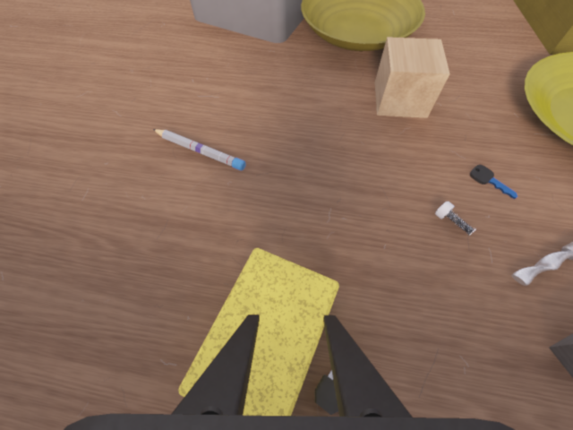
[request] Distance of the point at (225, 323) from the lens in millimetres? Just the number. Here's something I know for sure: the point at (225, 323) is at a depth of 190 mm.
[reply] 190
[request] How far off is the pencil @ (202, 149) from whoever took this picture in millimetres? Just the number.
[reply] 297
